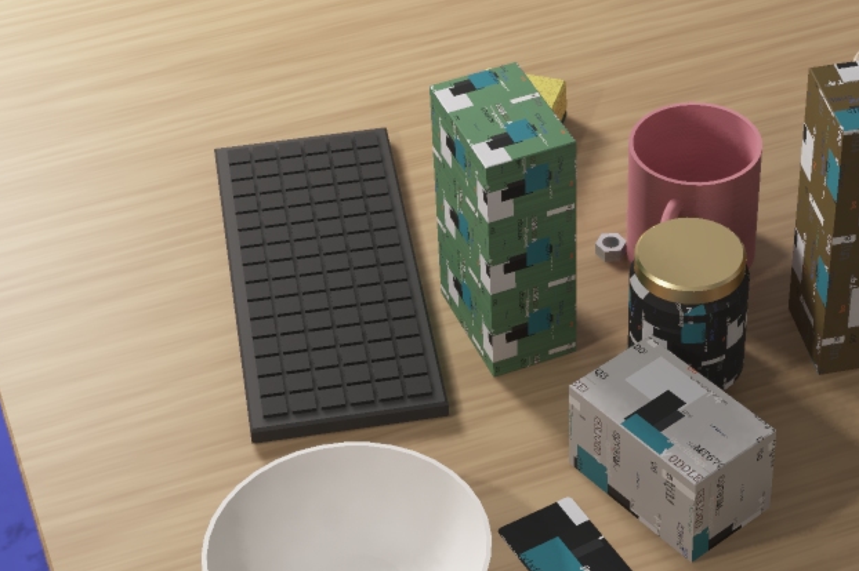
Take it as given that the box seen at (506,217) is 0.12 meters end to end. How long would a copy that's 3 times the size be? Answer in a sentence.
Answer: That comes to 0.36 meters.
